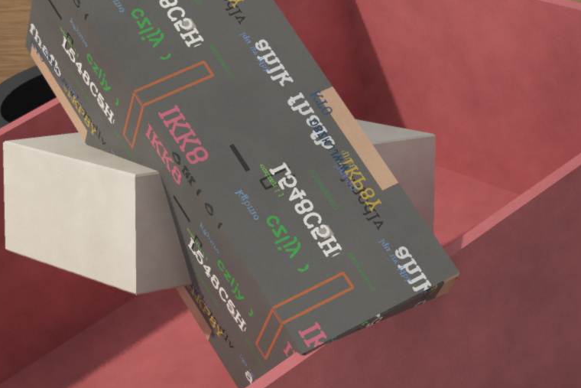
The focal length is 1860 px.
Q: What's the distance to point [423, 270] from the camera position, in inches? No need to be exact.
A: 27
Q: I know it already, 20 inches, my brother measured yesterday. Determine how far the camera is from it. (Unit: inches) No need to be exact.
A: 20
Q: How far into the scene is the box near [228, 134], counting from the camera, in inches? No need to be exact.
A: 20
